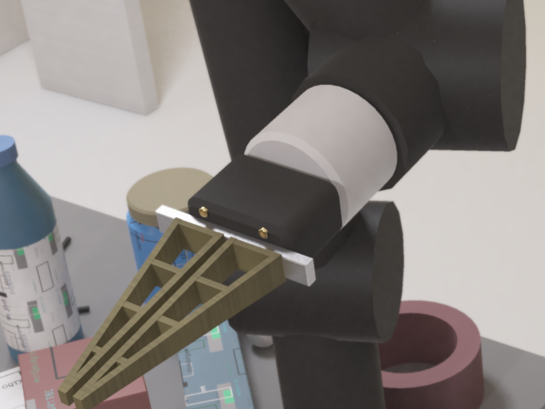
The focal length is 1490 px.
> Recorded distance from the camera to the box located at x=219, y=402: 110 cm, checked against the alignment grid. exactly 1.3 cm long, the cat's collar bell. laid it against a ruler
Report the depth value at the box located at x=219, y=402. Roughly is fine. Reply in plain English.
110 cm, going by the figure you gave.
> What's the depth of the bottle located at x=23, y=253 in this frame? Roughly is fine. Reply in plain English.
The depth is 117 cm.
